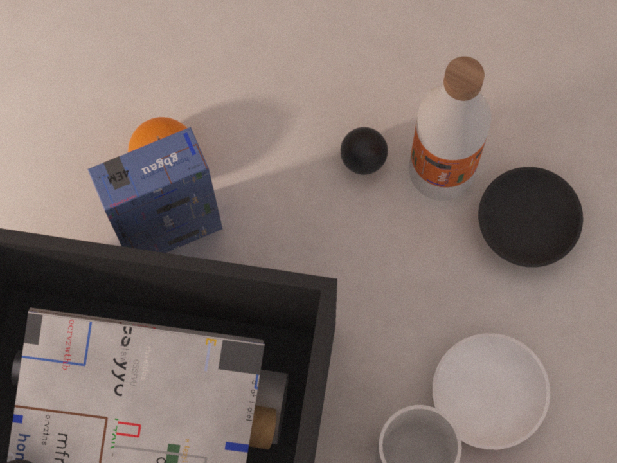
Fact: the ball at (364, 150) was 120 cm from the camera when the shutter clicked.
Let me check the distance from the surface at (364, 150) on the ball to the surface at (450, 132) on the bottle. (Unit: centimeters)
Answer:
12.2 cm
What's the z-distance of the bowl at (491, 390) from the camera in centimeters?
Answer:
118.1 cm
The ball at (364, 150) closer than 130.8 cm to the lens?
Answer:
yep
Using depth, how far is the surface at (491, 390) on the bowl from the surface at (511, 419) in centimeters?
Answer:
2.7 cm
